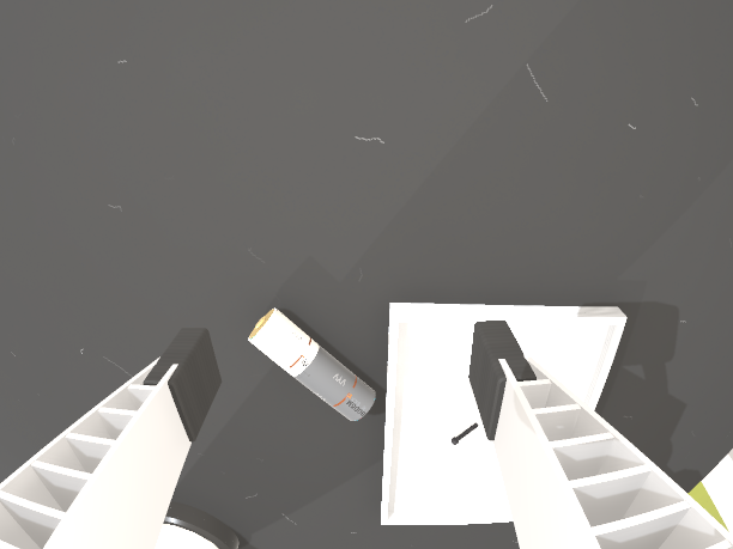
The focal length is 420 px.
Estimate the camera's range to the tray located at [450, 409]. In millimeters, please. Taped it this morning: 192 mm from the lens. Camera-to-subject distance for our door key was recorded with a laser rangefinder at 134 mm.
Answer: 192 mm
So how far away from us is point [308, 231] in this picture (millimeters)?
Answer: 162 mm
